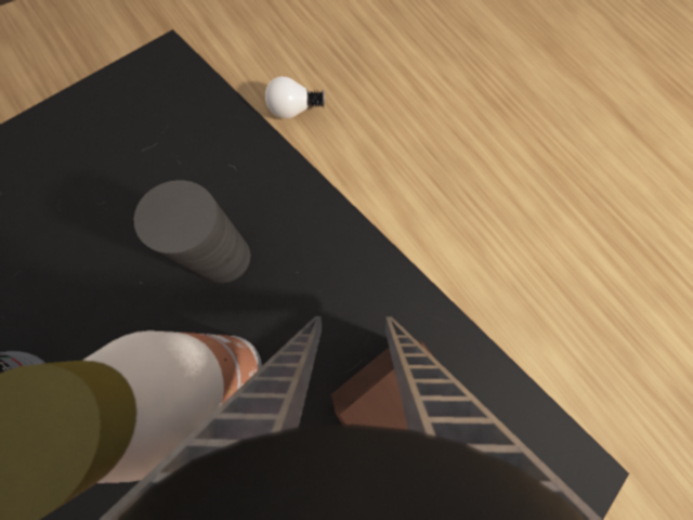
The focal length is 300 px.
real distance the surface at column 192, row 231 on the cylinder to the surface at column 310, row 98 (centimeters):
15
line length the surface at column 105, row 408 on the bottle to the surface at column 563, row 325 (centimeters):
26.5
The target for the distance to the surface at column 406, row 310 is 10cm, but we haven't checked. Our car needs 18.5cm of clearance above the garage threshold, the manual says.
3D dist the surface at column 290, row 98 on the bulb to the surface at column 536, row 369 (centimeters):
26.6
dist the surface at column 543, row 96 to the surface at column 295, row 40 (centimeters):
23.4
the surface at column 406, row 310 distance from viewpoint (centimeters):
21.3
